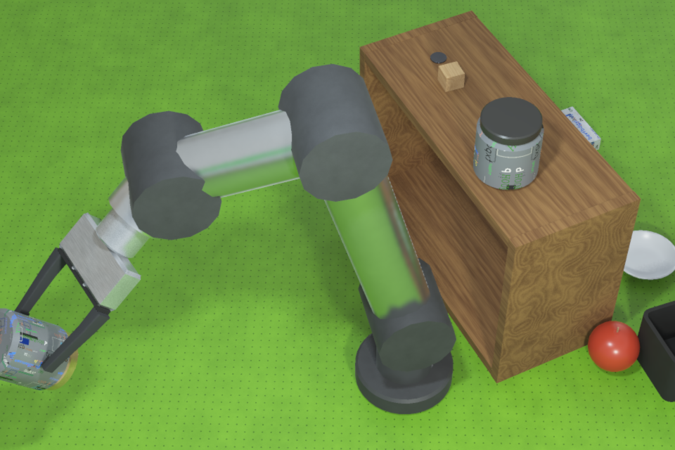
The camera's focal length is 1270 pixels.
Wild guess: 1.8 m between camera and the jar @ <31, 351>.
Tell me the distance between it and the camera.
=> Approximately 1.57 m.
